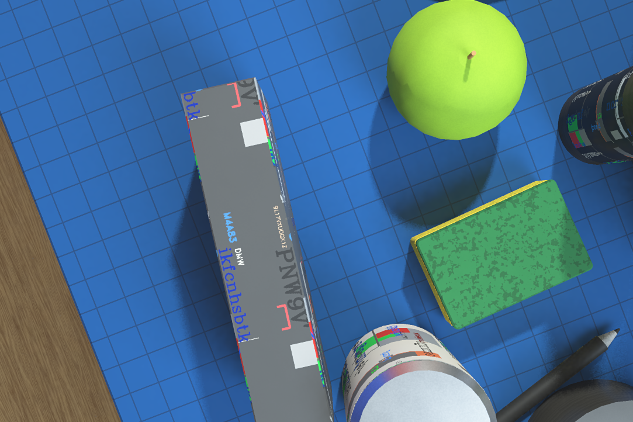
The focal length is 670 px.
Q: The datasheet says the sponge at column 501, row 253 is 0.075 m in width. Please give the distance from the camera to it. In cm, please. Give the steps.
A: Real size ~ 7.5 cm (from the question)
Opposite edges: (480, 206), (522, 299)
Apparent size = sqrt((522 - 480)**2 + (299 - 206)**2) = 102 px
Distance = focal length * real size / apparent size = 670 * 7.5 / 102 = 49.3 cm
